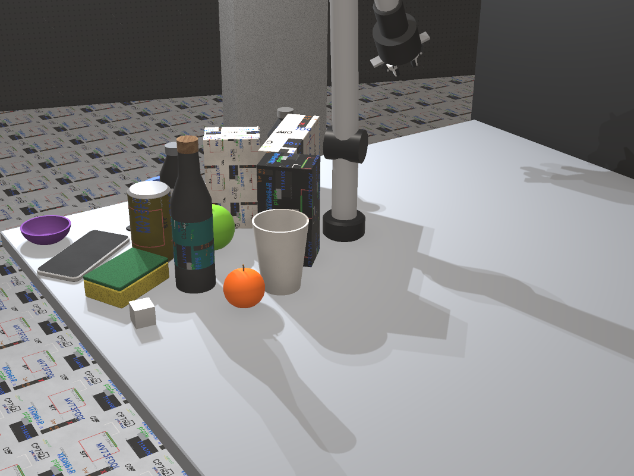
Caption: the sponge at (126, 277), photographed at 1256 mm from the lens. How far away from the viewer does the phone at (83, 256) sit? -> 1375 mm
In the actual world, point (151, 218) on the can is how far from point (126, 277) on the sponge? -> 112 mm
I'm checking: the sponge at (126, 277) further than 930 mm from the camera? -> yes
